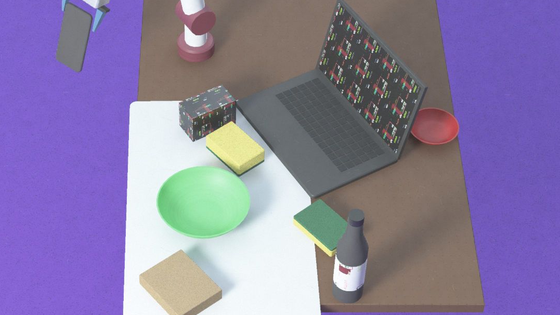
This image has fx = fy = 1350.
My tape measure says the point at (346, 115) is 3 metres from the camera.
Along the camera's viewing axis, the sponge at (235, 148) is 2.89 metres out.
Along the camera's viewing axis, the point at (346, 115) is 3 metres out.
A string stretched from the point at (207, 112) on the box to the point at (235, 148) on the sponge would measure 0.1 metres.
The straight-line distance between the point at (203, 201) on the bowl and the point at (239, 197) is 0.08 metres.
